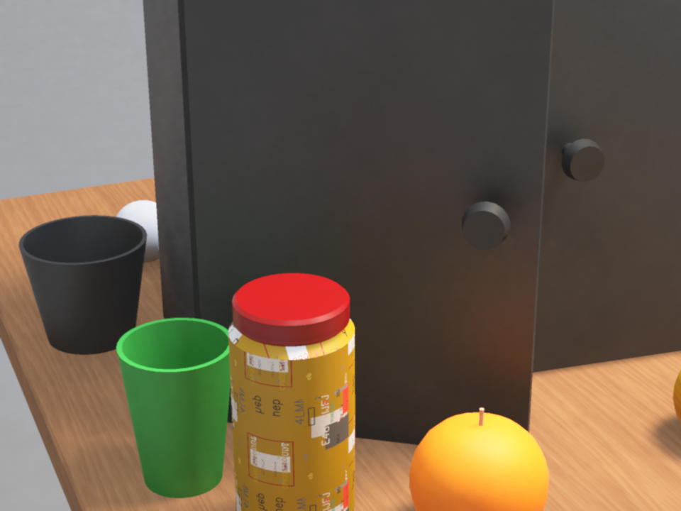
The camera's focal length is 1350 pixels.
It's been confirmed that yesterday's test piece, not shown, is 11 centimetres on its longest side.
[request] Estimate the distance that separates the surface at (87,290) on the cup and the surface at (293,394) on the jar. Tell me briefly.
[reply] approx 29.5 centimetres
